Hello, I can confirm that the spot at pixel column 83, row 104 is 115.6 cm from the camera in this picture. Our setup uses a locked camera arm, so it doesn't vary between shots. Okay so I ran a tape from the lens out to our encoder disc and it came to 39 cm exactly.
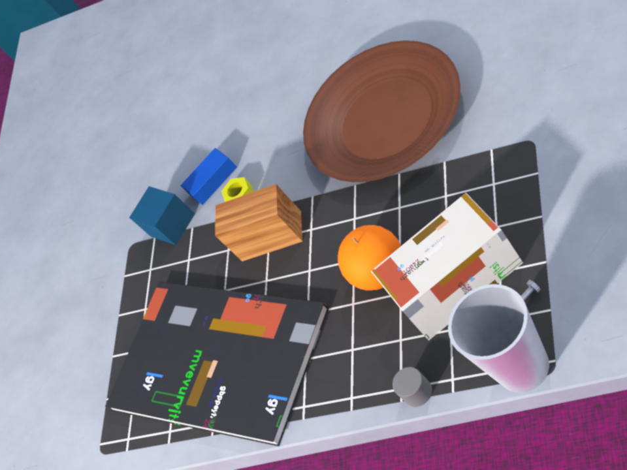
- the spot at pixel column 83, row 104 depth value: 115.6 cm
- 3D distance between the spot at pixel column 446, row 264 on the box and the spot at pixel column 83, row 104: 52 cm
